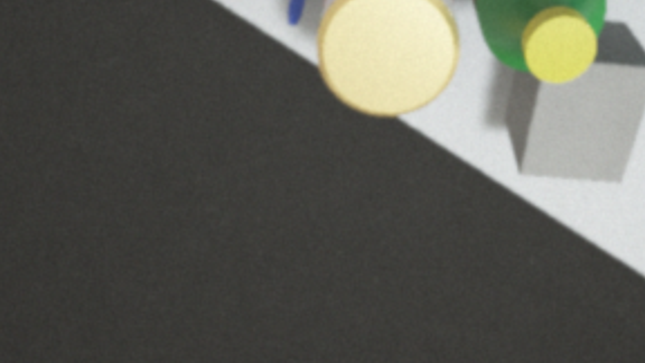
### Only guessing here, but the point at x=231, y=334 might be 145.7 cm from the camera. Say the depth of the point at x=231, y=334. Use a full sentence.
Seen from the camera, the point at x=231, y=334 lies at a depth of 150 cm.

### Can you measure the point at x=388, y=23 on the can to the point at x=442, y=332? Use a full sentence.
A string stretched from the point at x=388, y=23 on the can to the point at x=442, y=332 would measure 117.5 cm.

